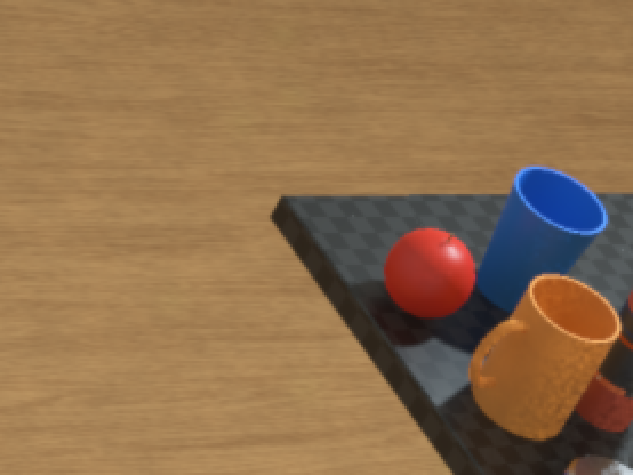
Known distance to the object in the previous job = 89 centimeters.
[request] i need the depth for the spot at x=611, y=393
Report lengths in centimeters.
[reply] 361 centimeters
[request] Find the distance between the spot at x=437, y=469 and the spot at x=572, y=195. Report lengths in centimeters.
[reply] 113 centimeters
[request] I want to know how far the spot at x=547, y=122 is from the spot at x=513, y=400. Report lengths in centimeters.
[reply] 203 centimeters
